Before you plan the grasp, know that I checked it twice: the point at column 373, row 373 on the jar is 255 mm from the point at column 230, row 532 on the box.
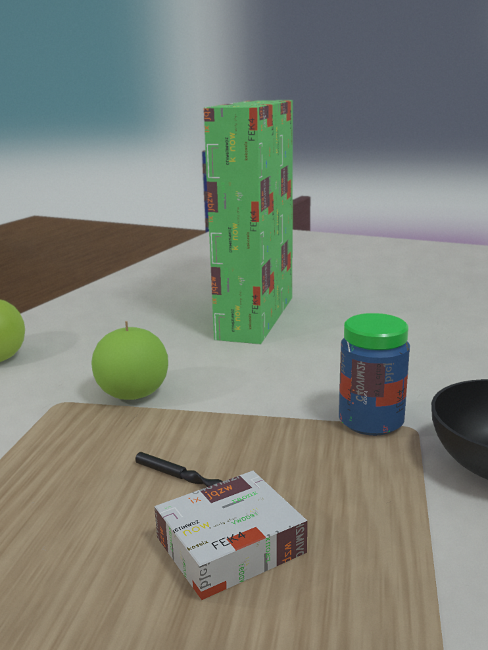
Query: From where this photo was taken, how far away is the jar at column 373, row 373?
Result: ~697 mm
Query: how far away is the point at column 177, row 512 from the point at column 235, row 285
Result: ~472 mm
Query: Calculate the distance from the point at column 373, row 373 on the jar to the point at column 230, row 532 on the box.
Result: 255 mm
